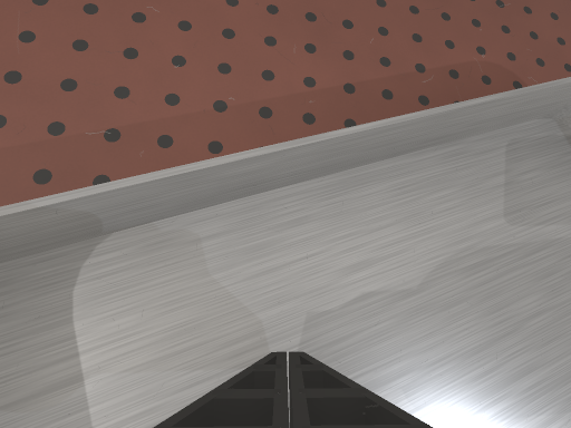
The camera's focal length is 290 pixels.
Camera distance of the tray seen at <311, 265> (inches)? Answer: 4.5
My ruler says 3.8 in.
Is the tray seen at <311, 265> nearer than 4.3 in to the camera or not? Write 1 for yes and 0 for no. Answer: 1
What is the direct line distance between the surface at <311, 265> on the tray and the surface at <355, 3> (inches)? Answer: 4.9
